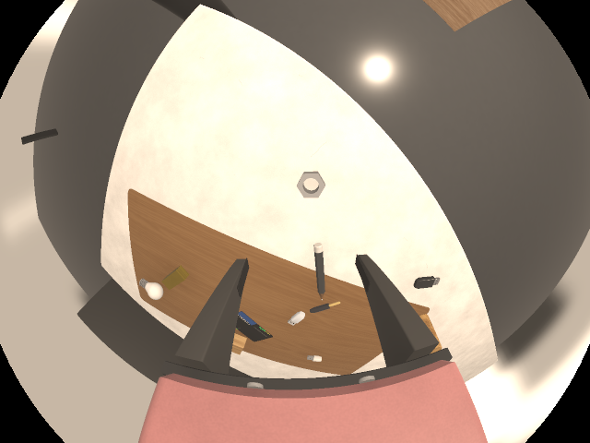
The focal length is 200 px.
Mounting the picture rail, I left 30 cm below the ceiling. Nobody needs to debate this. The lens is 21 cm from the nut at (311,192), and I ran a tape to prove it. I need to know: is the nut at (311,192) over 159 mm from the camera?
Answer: Yes.
